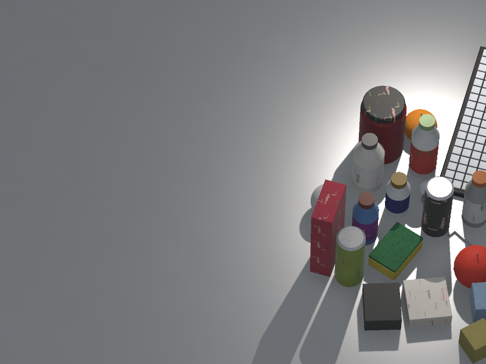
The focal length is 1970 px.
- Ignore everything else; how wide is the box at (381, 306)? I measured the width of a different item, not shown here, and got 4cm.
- Probably around 7cm.
